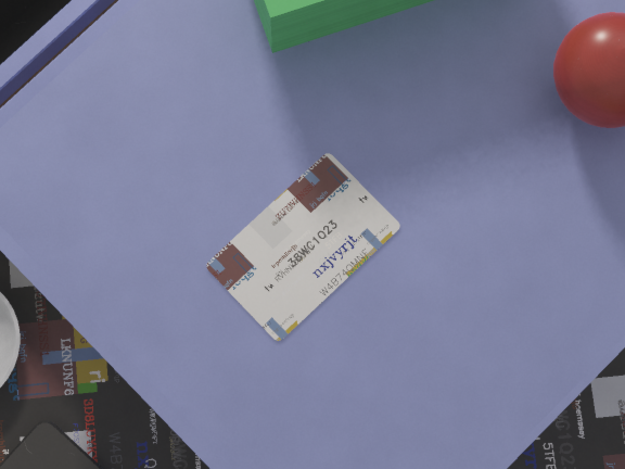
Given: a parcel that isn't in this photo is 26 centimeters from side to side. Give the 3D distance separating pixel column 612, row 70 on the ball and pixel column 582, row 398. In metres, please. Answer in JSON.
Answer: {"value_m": 0.539}
